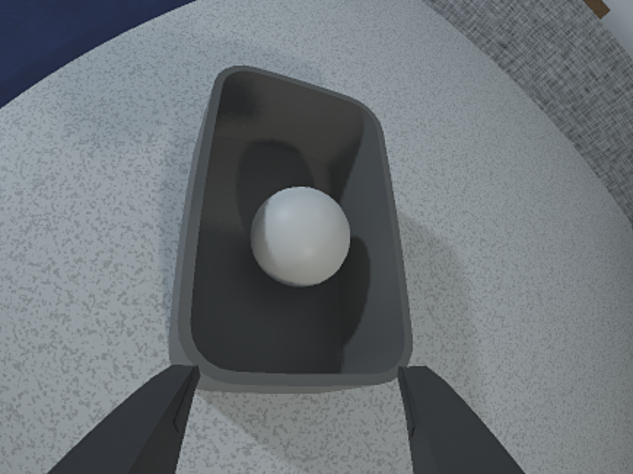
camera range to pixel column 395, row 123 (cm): 41.9
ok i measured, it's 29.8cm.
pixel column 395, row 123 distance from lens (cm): 29.8
